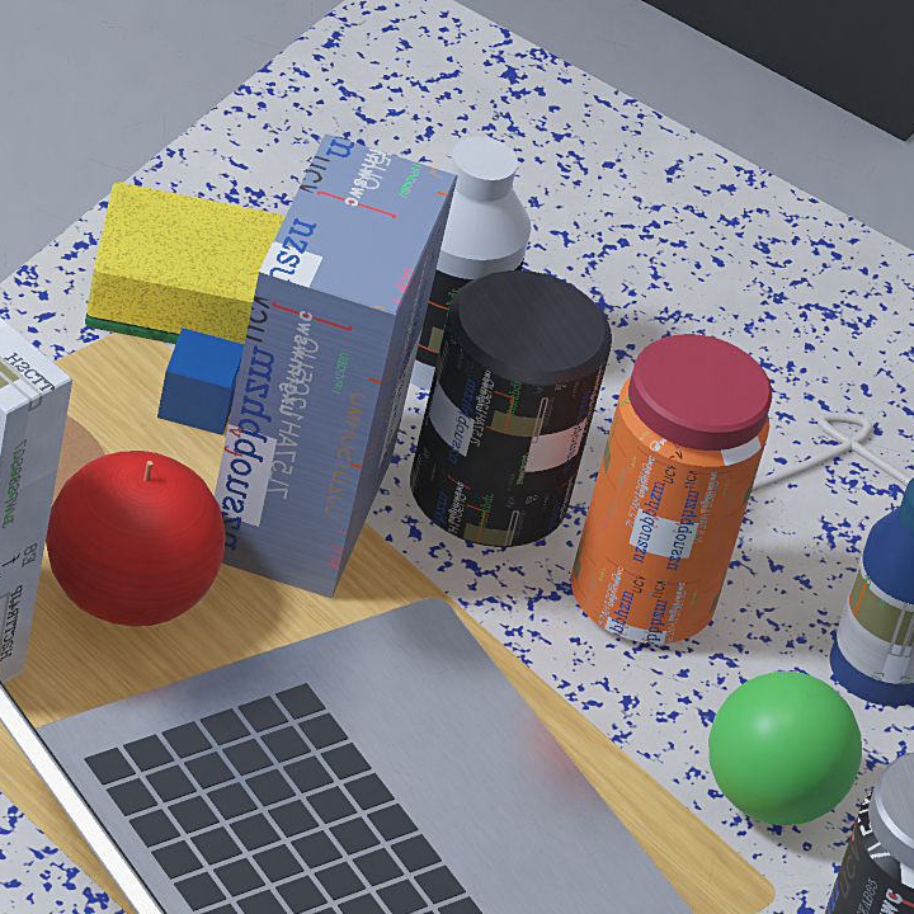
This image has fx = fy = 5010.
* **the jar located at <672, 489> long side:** 0.15m
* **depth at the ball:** 2.14m
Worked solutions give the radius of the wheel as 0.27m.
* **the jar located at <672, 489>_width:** 0.07m
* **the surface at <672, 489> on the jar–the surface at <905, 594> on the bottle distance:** 0.12m
